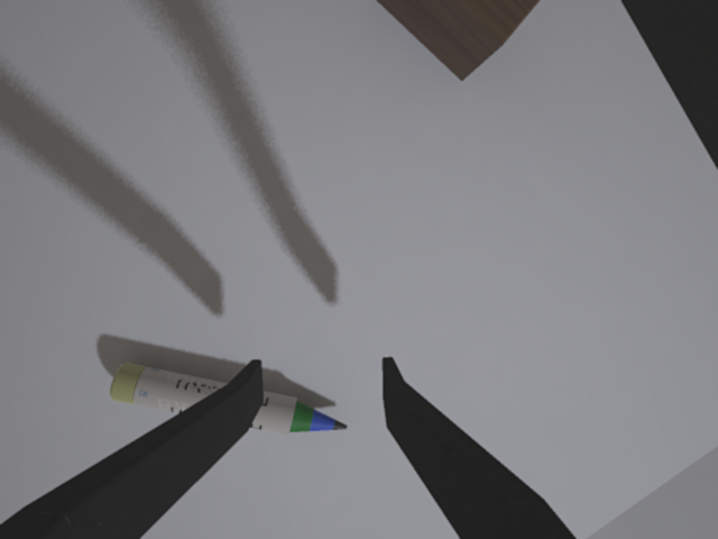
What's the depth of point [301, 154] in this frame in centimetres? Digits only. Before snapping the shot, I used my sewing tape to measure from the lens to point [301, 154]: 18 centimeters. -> 18
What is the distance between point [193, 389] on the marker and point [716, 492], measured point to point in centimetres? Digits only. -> 25.3
